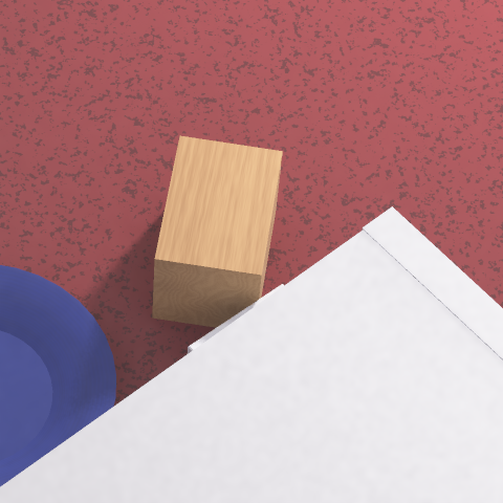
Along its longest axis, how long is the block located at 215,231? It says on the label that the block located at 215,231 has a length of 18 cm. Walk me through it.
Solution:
Actual span = 18.0 cm (as stated)
So the length is 18.0 cm.
